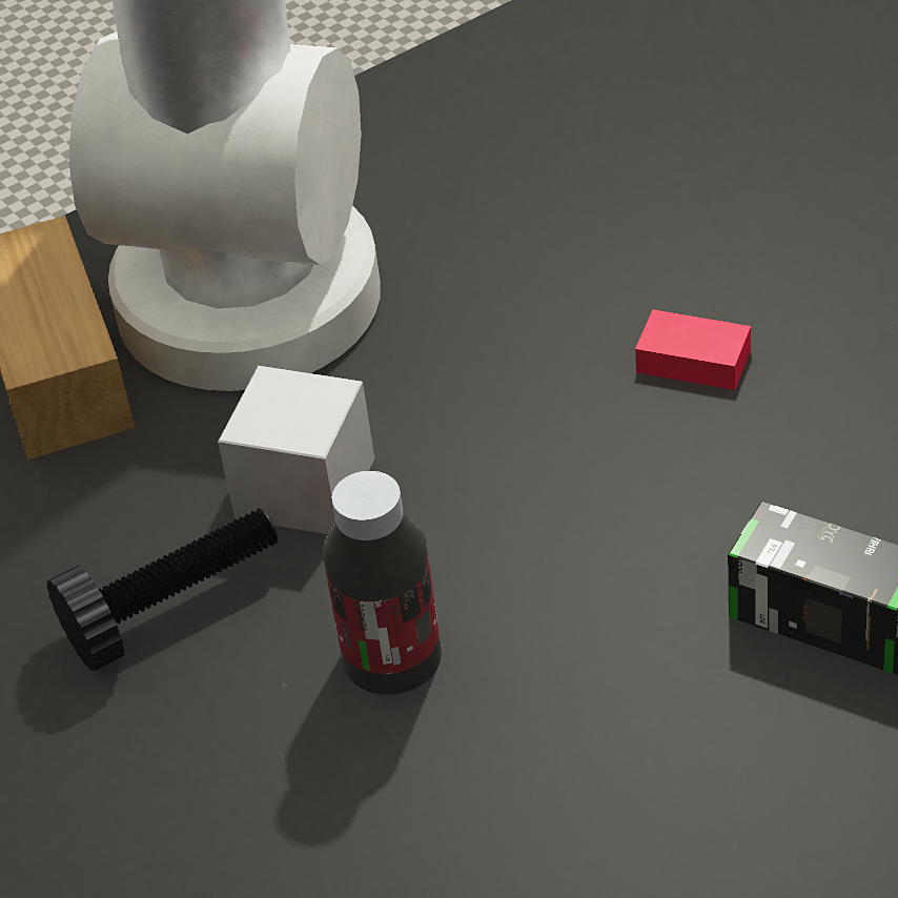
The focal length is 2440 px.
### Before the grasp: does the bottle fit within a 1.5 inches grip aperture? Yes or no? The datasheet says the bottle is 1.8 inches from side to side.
No

